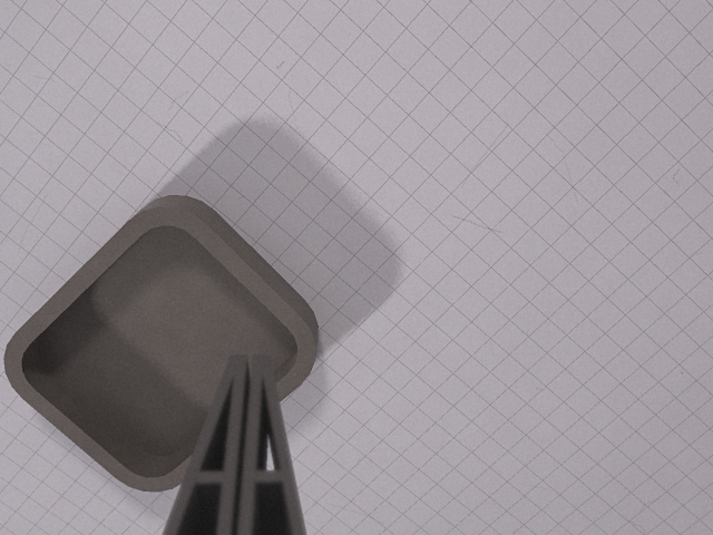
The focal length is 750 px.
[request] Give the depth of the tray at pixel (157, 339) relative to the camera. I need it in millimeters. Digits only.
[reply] 338
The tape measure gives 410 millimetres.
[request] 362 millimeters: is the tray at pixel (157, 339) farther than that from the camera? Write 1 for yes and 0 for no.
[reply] 1
